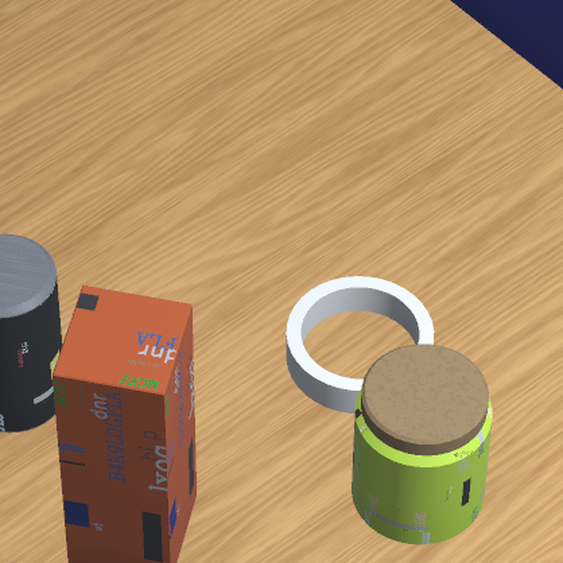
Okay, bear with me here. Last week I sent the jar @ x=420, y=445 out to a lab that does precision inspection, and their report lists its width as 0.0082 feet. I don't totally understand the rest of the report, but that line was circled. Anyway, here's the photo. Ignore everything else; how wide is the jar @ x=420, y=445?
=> That 0.0082 feet doesn't fit this picture. I'd estimate 0.3 feet.
